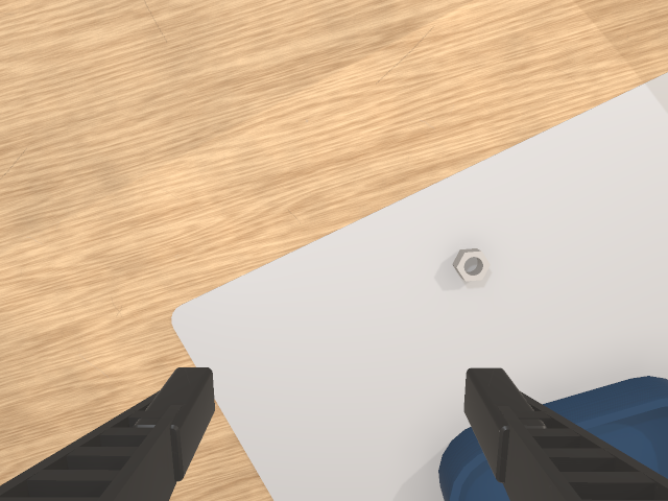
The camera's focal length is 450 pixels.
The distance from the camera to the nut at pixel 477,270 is 30 centimetres.
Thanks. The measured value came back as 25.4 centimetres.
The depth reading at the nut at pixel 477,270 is 25.4 centimetres.
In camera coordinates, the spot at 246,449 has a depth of 27.5 centimetres.
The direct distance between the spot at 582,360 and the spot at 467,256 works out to 10.1 centimetres.
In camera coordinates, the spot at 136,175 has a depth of 24.3 centimetres.
